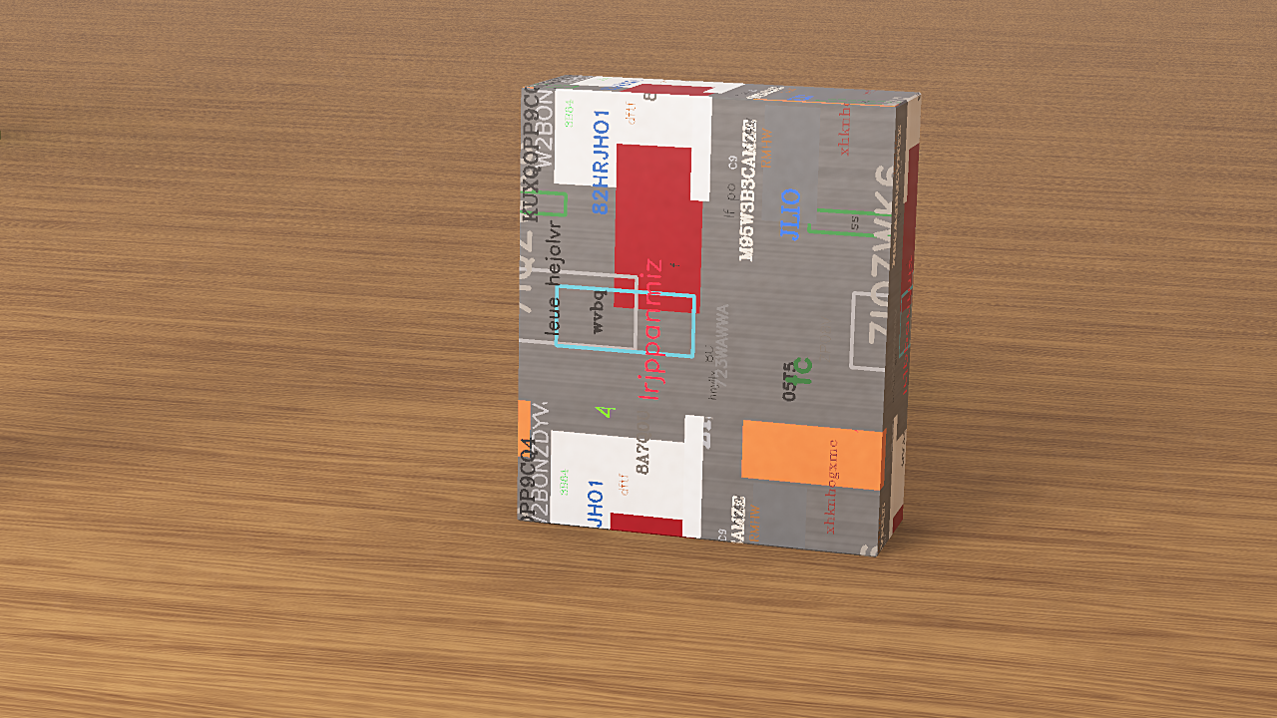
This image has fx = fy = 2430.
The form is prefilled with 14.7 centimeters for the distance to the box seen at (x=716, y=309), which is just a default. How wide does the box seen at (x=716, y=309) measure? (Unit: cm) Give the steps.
Distance ≈ 106.3 cm
Opposite edges: (519, 307), (910, 324)
Apparent size = sqrt((910 - 519)^2 + (324 - 307)^2) = 391 px
Actual size = distance * apparent size / focal length = 106.3 * 391 / 2430 = 17.1 cm
